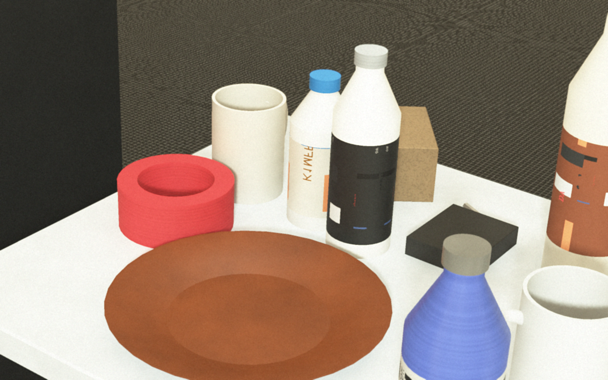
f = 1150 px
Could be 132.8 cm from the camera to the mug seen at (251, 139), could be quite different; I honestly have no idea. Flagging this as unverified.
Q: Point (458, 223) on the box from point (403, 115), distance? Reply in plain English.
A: It comes to 17.5 cm.
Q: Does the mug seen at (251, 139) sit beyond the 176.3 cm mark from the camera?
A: No
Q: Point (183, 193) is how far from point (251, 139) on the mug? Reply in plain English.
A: Looks like 9.2 cm.
